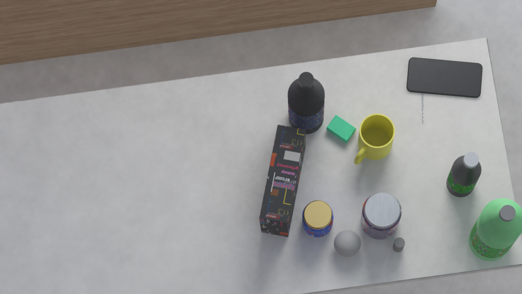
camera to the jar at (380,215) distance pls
3.23m
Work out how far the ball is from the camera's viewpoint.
3.3m
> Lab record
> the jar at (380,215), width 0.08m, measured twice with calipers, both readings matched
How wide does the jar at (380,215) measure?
0.08m
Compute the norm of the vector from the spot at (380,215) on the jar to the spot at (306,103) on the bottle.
0.28m
